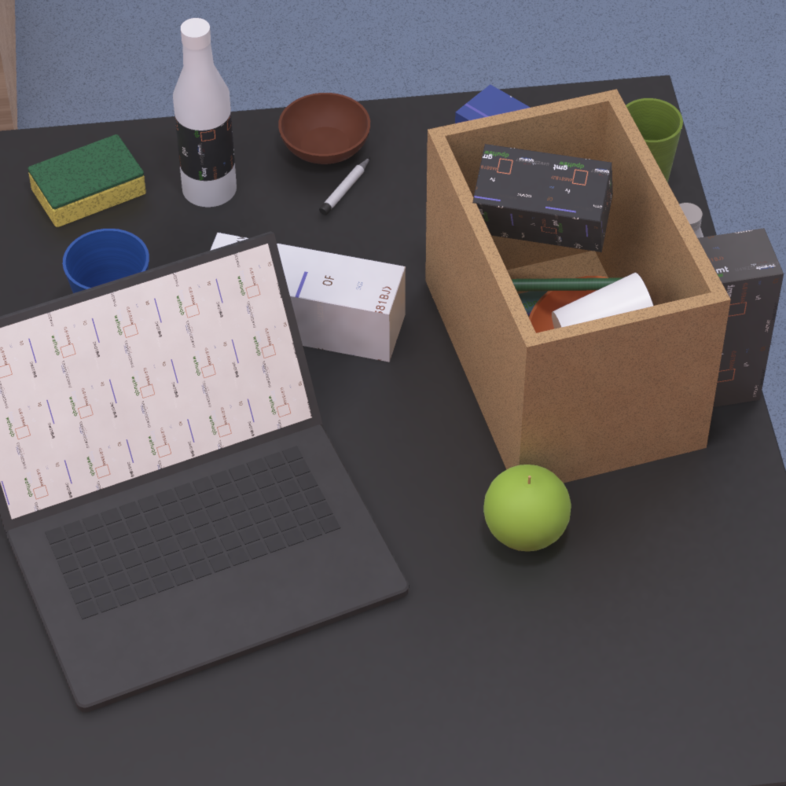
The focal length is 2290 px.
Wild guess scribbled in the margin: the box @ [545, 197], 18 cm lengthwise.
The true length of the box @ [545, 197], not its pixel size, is 13 cm.
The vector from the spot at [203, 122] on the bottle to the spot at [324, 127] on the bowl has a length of 21 cm.
